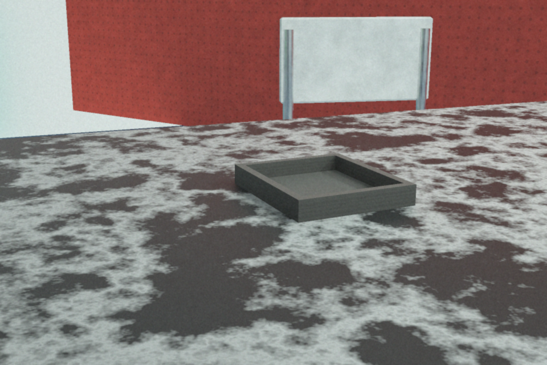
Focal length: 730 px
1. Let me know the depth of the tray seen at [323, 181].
About 52.6 centimeters.
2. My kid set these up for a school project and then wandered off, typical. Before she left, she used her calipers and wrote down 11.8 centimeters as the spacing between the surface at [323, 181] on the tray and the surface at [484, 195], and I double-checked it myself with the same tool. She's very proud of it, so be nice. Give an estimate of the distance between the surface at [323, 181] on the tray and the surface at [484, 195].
11.8 centimeters.
